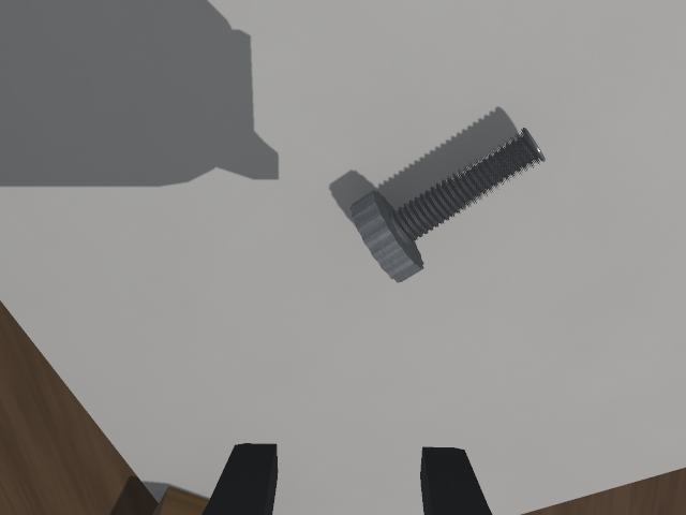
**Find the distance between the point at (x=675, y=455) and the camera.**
22.2 centimeters.

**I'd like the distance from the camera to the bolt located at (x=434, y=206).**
16.1 centimeters.

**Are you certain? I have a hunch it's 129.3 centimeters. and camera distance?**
16.1 centimeters.

